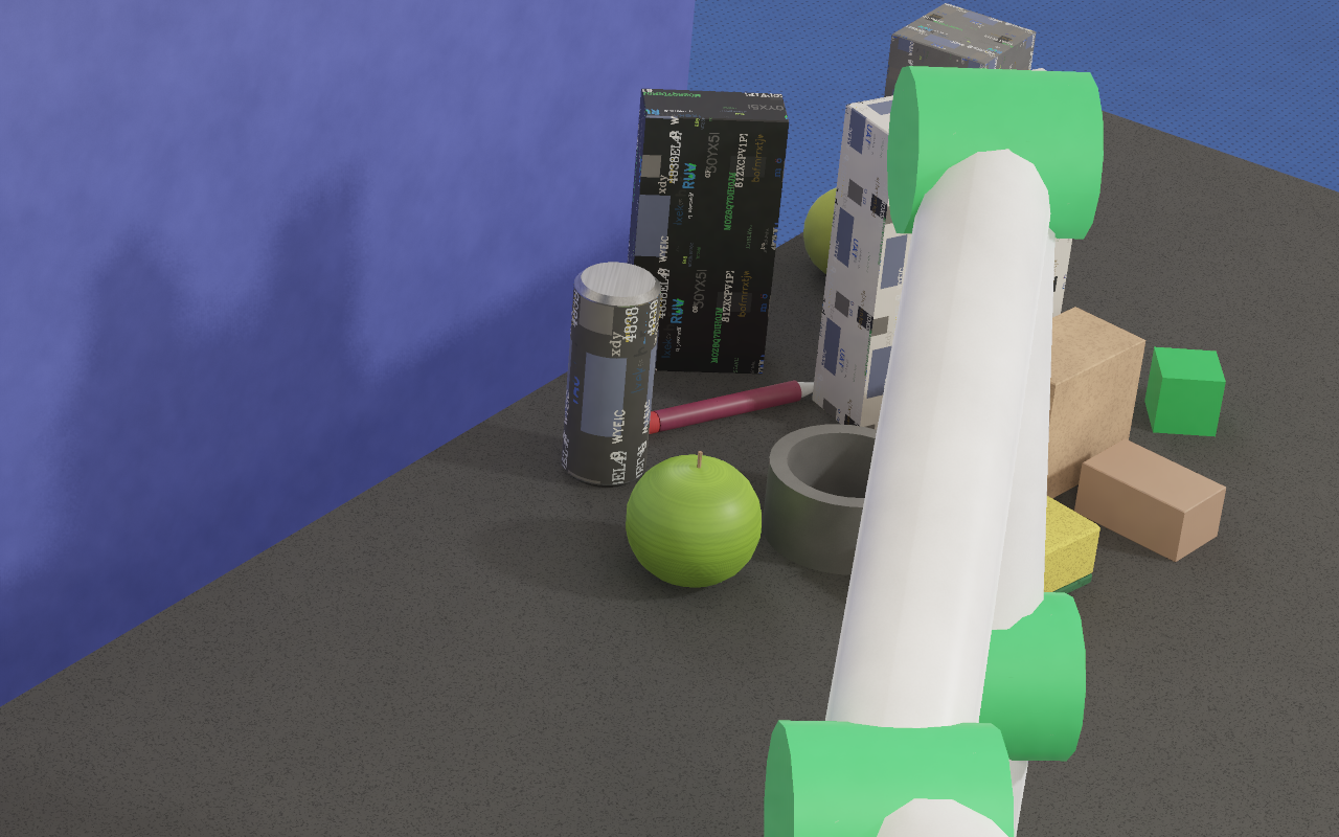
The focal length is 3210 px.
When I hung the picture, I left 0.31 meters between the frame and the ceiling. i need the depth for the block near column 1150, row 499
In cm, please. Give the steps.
True size ≈ 9.2 cm
Endpoints: (1082, 467), (1217, 532)
Apparent size = √((1217 − 1082)² + (532 − 467)²) = 150 px
Depth = focal length × true size / apparent size = 3210 × 9.2 / 150 = 196.9 cm
